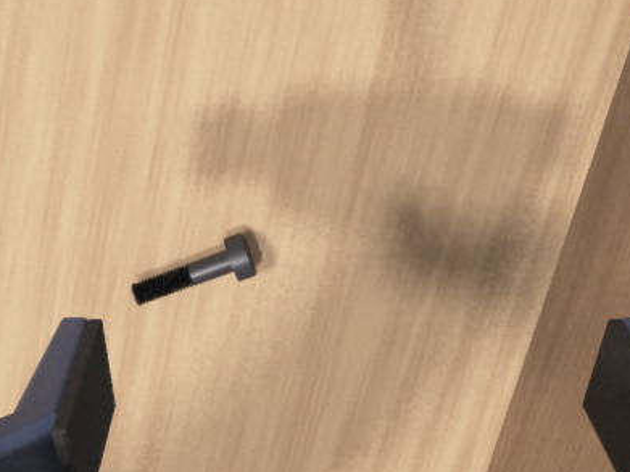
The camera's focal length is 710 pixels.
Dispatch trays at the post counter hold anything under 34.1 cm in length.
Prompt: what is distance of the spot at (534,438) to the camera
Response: 149.1 cm

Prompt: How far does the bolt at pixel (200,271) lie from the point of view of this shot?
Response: 28.4 cm

